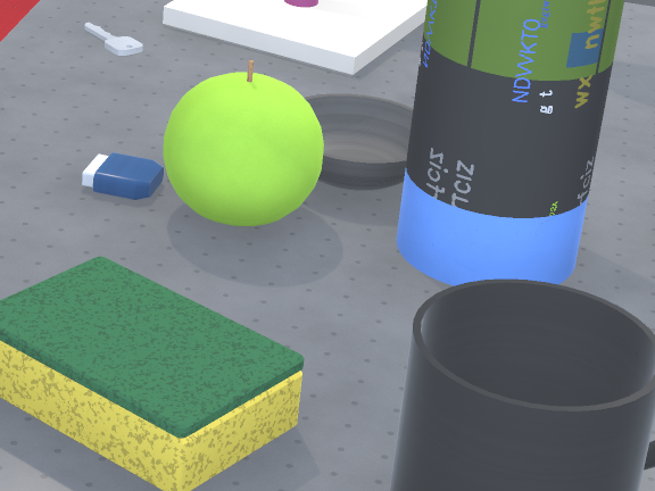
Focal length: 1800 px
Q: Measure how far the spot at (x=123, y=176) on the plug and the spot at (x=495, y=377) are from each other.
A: Somewhere around 10.2 inches.
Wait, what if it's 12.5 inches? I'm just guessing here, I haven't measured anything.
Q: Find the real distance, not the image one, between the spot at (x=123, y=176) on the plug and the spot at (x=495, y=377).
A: My estimate is 10.2 inches.
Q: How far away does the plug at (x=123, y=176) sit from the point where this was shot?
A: 34.8 inches.
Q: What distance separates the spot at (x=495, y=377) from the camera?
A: Roughly 27.7 inches.
